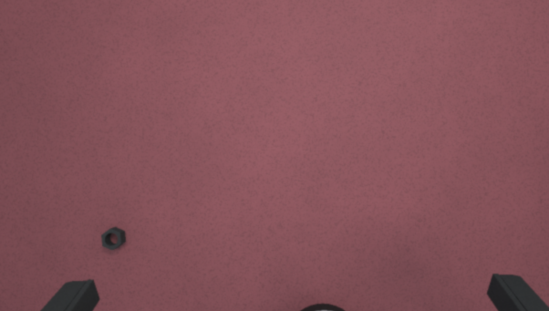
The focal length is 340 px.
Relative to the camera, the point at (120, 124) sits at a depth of 30.7 centimeters.
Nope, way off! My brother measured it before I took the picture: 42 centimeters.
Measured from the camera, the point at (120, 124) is 42 centimeters away.
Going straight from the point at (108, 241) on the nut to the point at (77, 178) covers 8.5 centimeters.
